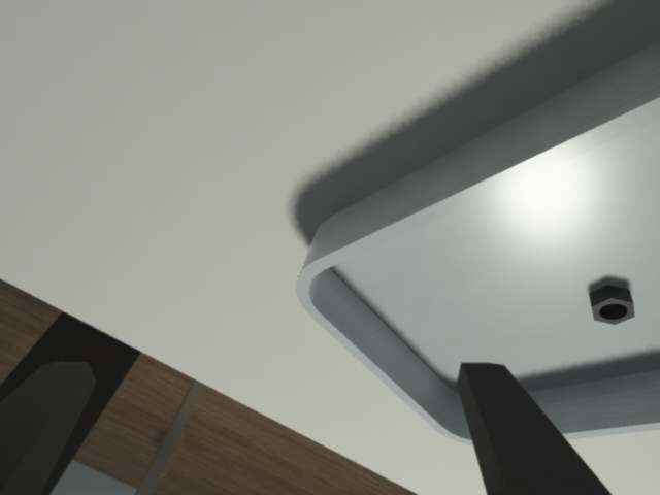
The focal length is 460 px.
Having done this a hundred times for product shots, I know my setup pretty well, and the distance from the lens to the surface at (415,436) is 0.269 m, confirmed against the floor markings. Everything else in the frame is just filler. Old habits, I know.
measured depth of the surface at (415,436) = 0.269 m
